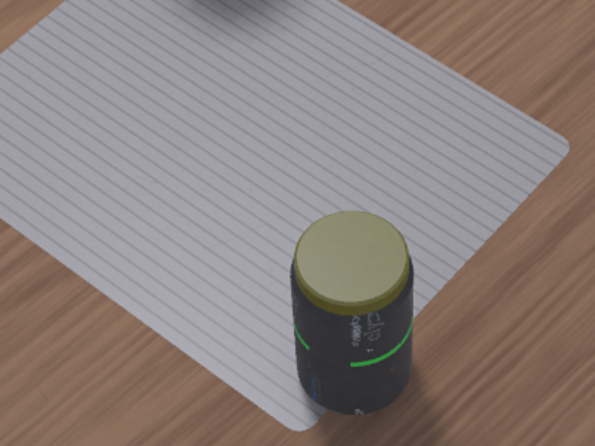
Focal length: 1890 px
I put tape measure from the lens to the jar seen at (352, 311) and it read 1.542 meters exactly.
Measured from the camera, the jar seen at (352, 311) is 1.542 meters away.
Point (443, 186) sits 1.82 meters from the camera.
